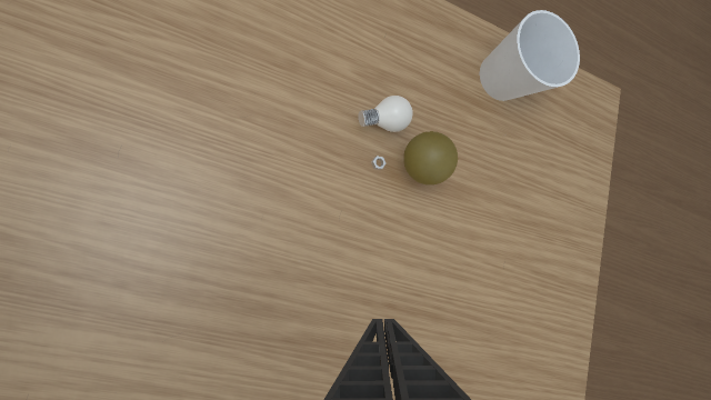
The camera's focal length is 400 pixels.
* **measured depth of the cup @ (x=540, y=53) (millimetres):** 481
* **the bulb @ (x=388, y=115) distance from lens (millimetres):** 413
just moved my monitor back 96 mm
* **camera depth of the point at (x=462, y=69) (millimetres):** 490
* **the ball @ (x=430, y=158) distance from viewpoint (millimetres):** 400
